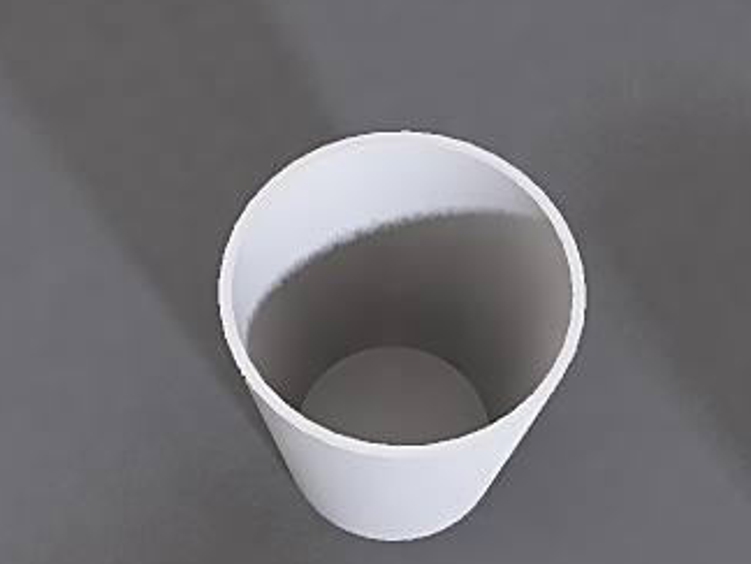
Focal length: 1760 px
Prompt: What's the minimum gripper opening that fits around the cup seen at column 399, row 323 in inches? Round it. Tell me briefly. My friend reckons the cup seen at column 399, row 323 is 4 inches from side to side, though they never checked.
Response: That'd be about 3 inches.

